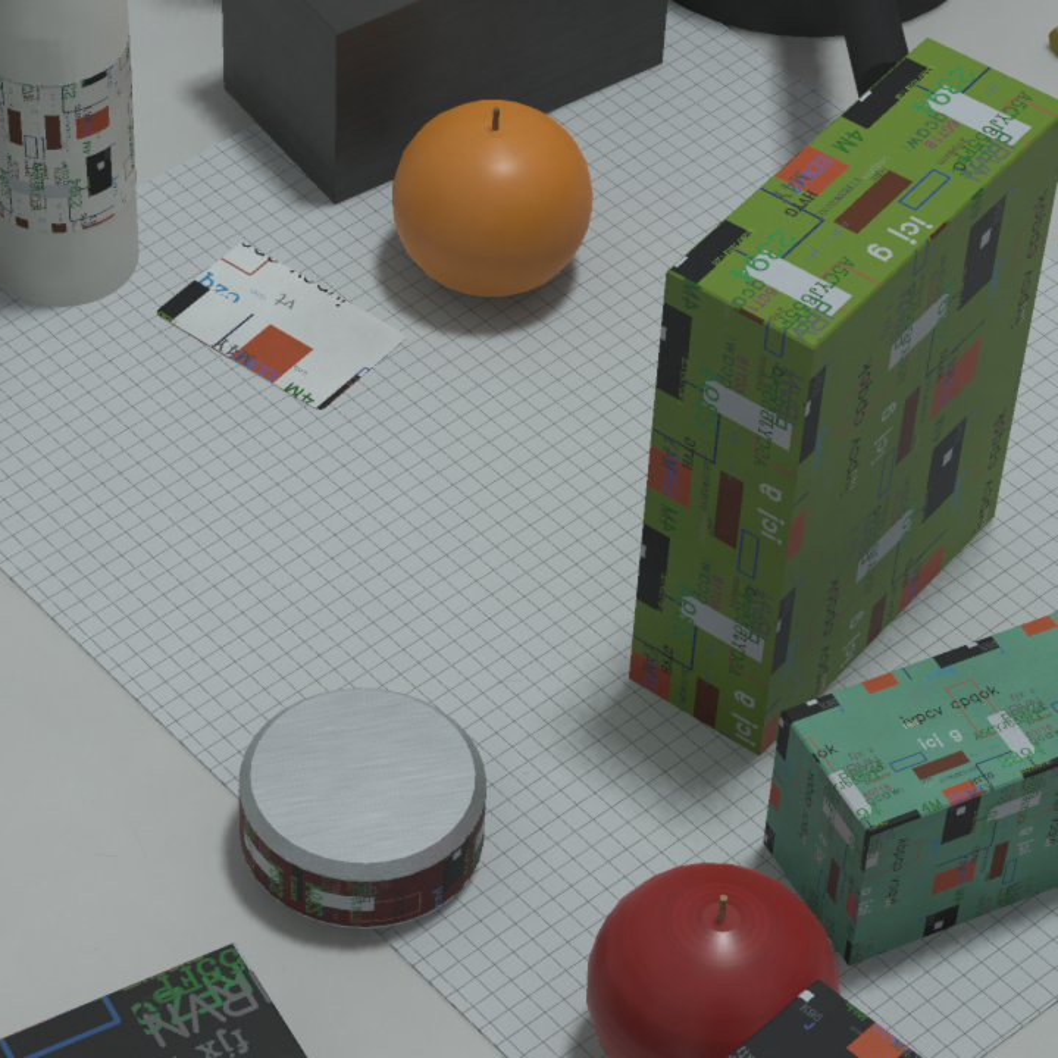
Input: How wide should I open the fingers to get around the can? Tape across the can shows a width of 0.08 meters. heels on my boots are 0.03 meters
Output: 0.08 meters.
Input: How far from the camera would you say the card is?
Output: Approx. 1.47 meters.
